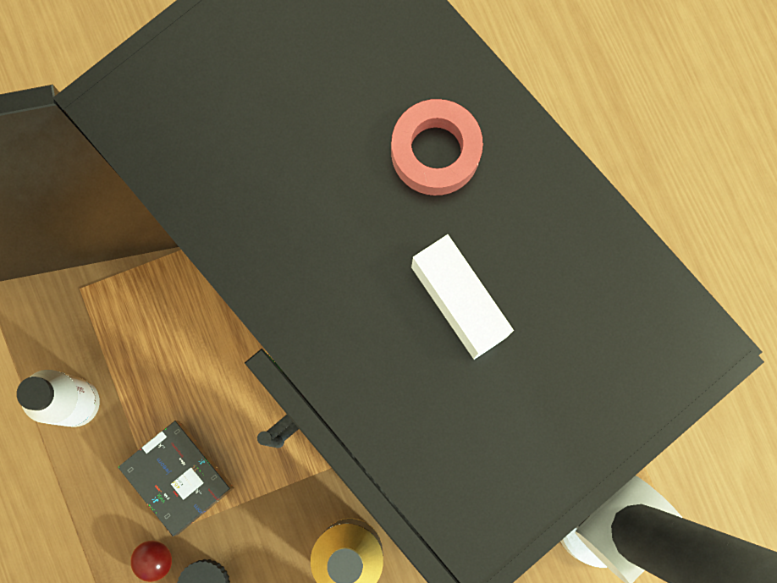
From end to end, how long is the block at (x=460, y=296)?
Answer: 6.9 centimetres
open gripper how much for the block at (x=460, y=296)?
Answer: 2.9 centimetres
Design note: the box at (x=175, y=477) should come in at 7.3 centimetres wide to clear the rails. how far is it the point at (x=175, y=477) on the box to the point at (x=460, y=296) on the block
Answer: 52.1 centimetres
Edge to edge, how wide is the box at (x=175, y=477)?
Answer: 7.4 centimetres
